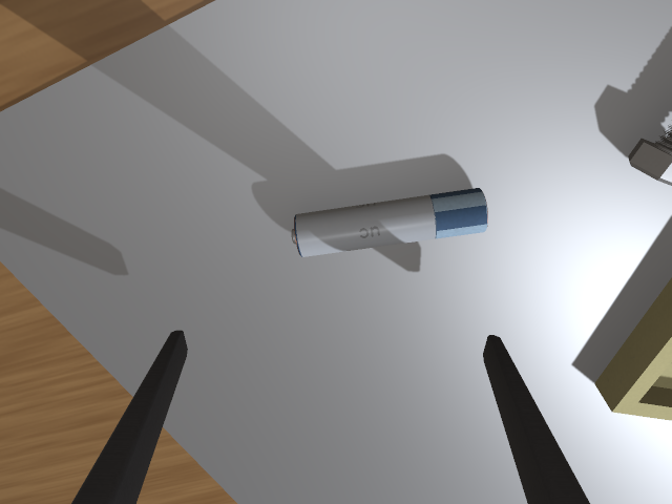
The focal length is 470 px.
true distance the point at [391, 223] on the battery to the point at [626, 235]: 6.4 cm
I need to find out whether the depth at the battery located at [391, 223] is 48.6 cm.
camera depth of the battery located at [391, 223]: 10.6 cm
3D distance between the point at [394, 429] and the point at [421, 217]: 8.8 cm
